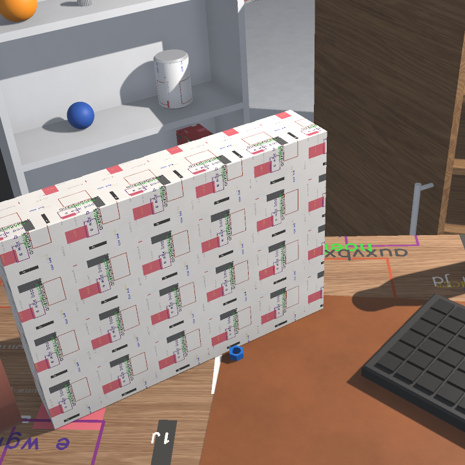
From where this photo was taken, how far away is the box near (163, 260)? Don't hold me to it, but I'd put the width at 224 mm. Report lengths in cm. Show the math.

Real size ≈ 28.7 cm
Endpoints: (15, 319), (325, 220)
Size in pixels = sqrt((325 - 15)^2 + (319 - 220)^2) = 325 px
Focal length ≈ 680 px
Depth = focal length * real size / size in pixels = 680 * 28.7 / 325 = 60.0 cm
